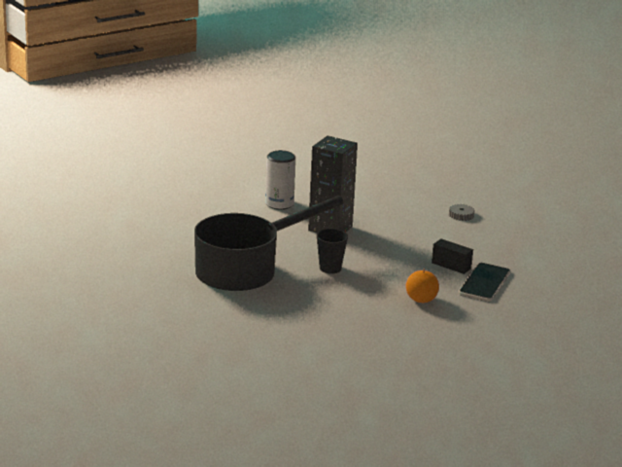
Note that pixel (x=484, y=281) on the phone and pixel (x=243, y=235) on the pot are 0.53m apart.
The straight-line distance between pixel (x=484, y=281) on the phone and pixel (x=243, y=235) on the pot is 0.53m.
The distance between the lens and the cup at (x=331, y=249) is 3.08m.
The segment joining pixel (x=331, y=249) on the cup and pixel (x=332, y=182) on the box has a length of 0.2m.
